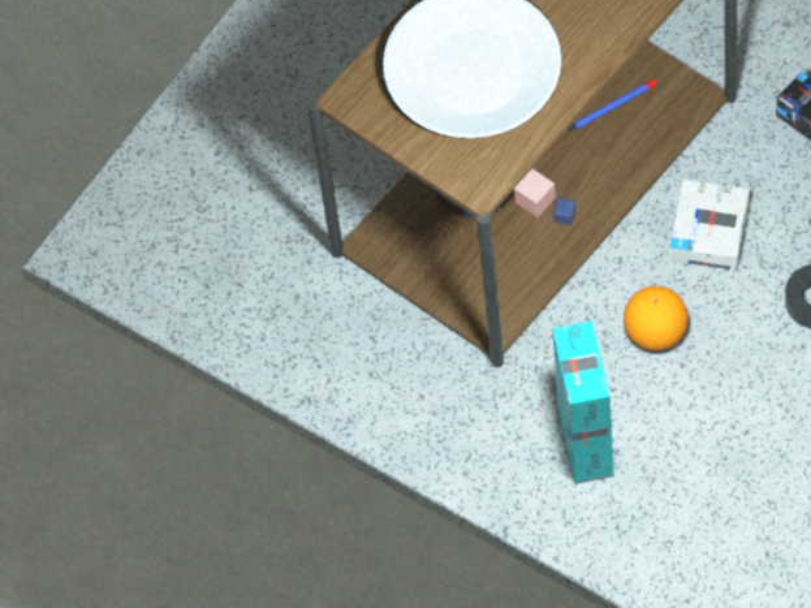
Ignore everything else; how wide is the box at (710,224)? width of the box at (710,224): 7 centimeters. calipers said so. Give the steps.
True size = 7.0 cm (your figure)
No estimate is needed, so the answer is 7.0 cm.
